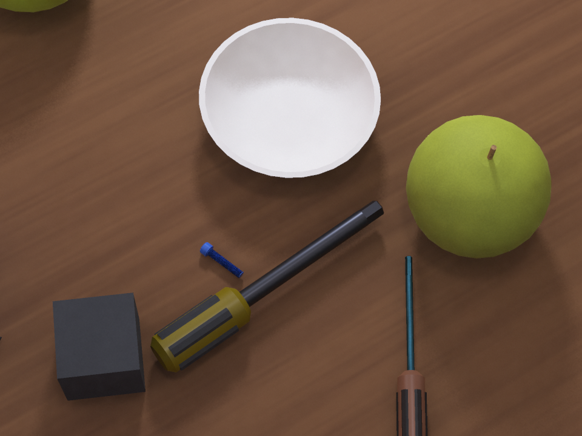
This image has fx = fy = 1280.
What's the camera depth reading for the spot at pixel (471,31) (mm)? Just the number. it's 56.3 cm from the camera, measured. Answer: 563
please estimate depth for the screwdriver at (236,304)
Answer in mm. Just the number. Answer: 491
